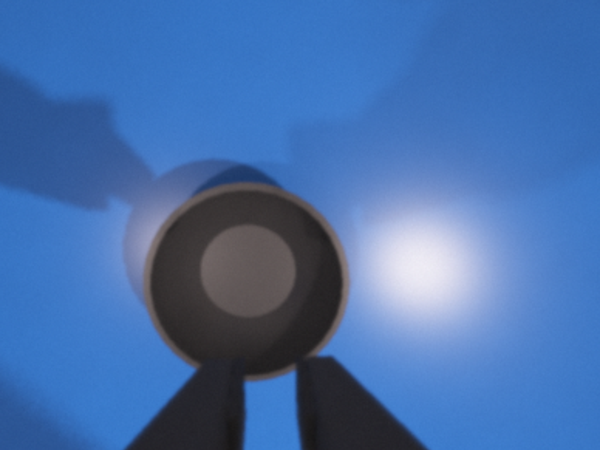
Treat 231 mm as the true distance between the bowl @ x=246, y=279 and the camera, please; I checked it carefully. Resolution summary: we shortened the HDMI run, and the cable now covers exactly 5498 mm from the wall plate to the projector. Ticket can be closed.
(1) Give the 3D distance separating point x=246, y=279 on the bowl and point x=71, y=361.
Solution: 101 mm
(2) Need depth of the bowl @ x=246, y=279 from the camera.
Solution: 231 mm
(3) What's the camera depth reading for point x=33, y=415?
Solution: 233 mm
